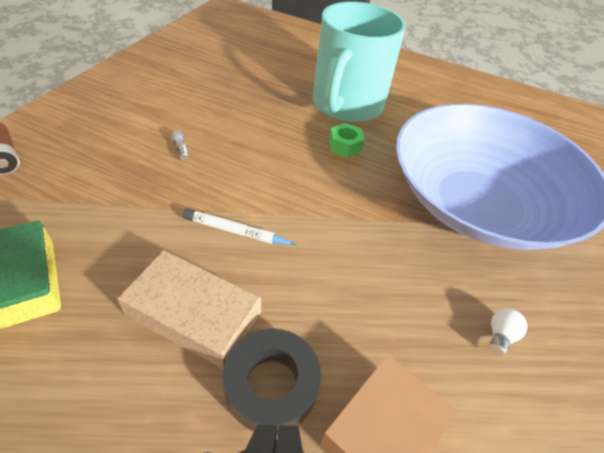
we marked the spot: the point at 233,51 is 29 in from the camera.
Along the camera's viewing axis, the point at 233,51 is 29 in out.
